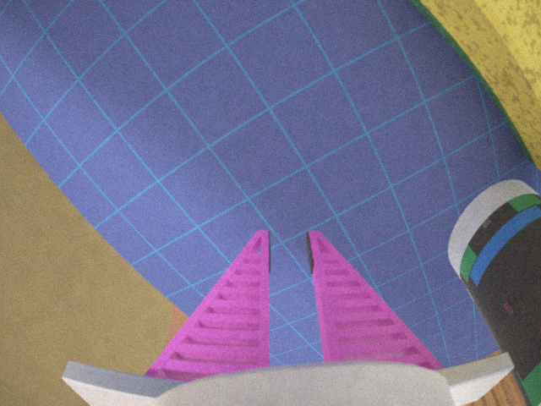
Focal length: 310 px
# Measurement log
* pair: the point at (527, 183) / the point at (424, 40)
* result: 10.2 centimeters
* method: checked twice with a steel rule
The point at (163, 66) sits 10.1 centimeters from the camera.
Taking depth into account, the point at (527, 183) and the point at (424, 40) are 10.2 centimeters apart.
